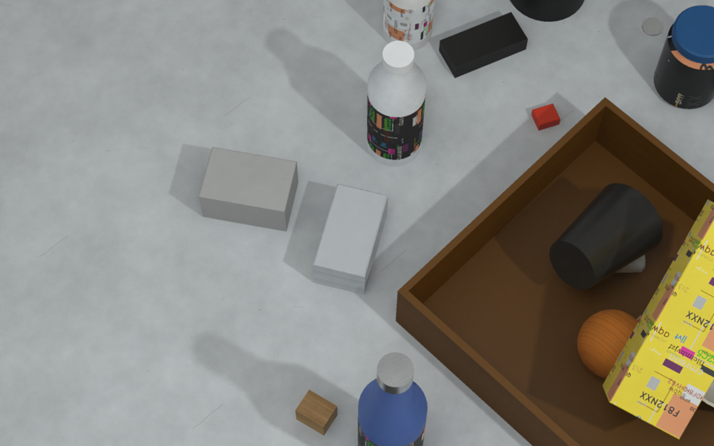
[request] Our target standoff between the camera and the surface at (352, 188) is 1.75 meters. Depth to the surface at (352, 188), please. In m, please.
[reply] Approx. 1.46 meters
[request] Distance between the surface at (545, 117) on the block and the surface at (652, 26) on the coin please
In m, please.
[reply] Approx. 0.17 meters
